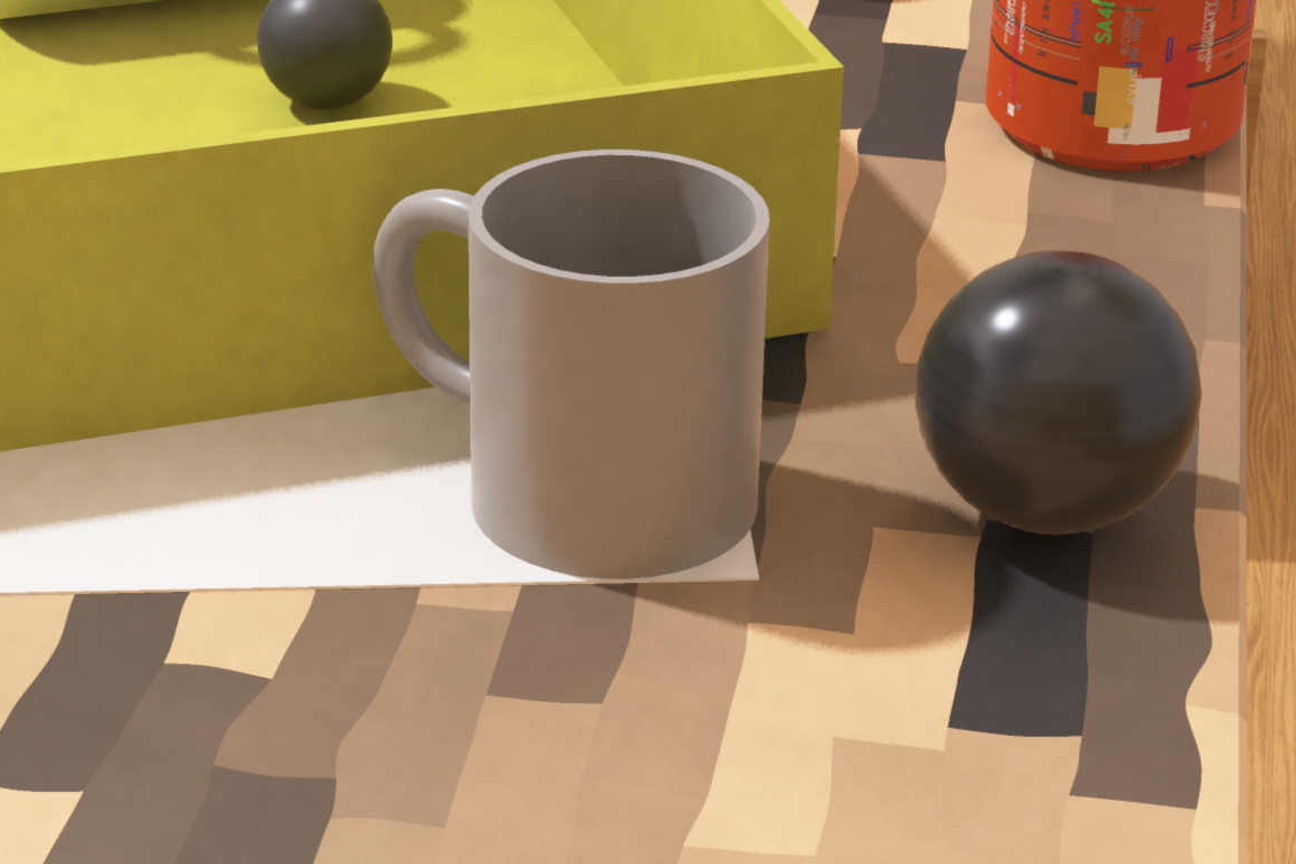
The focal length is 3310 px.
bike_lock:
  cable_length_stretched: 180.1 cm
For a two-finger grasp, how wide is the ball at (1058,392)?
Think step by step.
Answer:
Distance ≈ 76.5 cm
Endpoints: (916, 392), (1200, 392)
Apparent span = 1200 - 916 = 284 px
Actual span = distance × apparent span / focal length = 76.5 × 284 / 3310 = 6.6 cm
